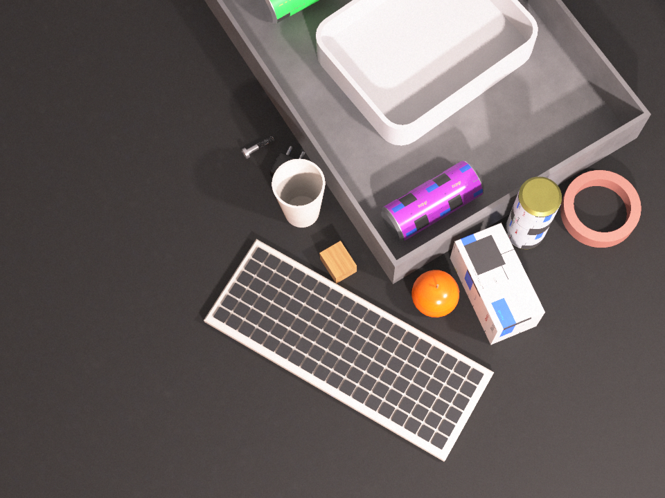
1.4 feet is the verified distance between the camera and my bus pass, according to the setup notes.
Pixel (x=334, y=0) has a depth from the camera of 5 feet.
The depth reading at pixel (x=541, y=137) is 5 feet.
